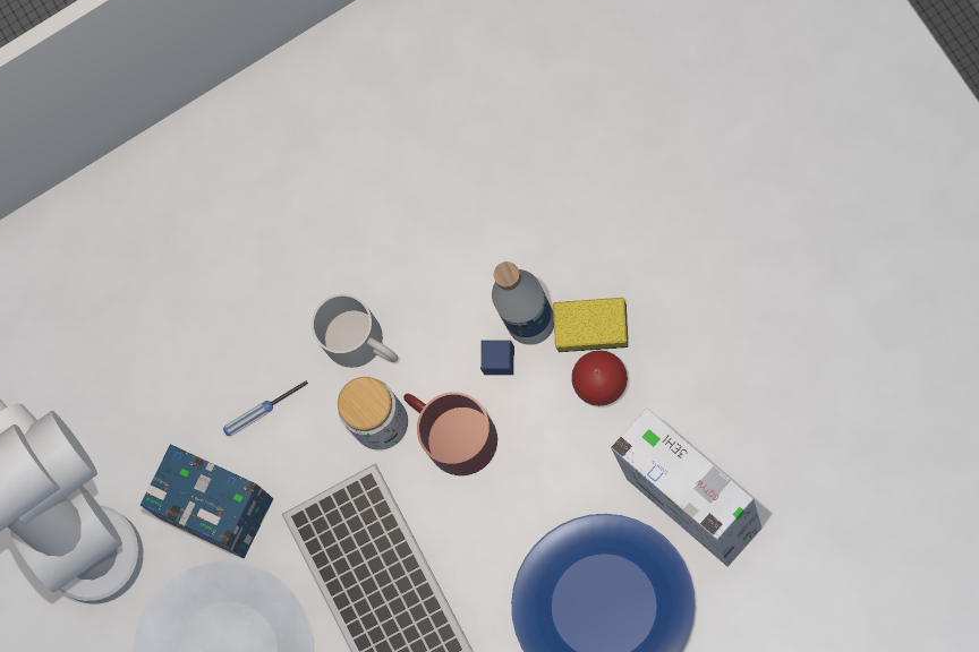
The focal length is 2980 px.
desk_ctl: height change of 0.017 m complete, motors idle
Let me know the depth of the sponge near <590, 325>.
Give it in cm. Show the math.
Actual size ≈ 6.0 cm
Edges: (588, 300), (592, 349)
Apparent size = √((592 - 588)² + (349 - 300)²) = 49 px
Depth = focal length × actual size / apparent size = 2980 × 6.0 / 49 = 364.9 cm
